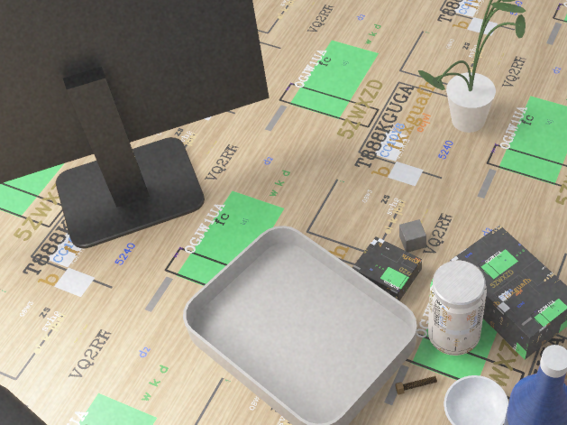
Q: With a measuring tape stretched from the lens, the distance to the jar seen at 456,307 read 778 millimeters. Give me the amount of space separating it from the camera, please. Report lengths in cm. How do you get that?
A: Distance from the camera ≈ 77.8 cm (from the question)
So the depth is 77.8 cm.
